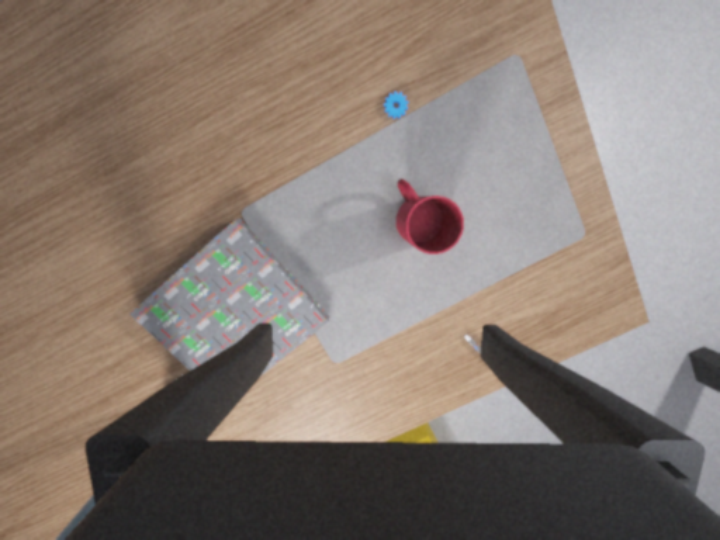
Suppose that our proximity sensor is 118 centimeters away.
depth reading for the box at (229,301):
52 centimeters.
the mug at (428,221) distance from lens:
52 centimeters.
